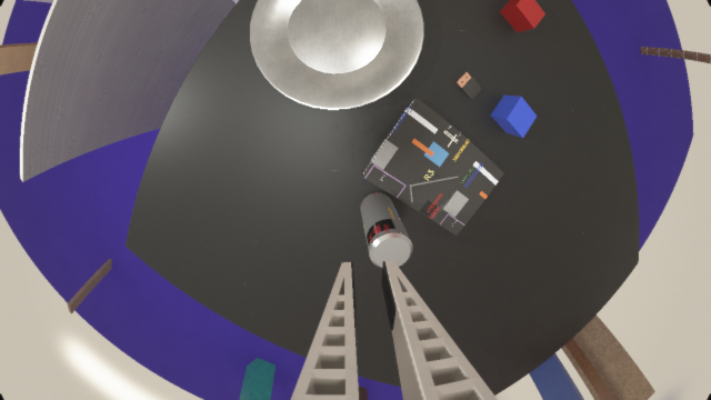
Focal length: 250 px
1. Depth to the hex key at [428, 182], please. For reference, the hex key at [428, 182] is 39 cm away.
39 cm
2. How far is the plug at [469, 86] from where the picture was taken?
~33.8 cm
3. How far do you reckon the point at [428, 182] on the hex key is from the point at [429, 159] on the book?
~3.8 cm
